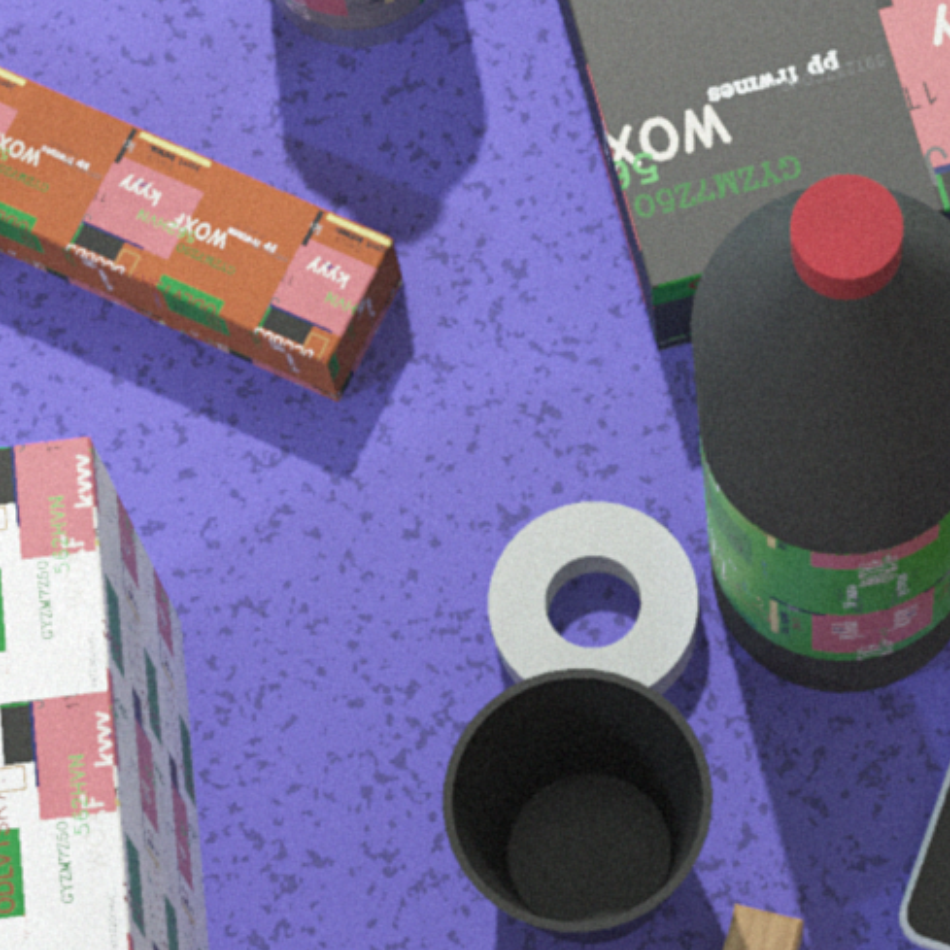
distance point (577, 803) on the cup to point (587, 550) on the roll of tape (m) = 0.08
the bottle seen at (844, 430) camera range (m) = 1.25
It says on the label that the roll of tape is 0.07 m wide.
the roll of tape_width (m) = 0.07
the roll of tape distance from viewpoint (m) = 1.51
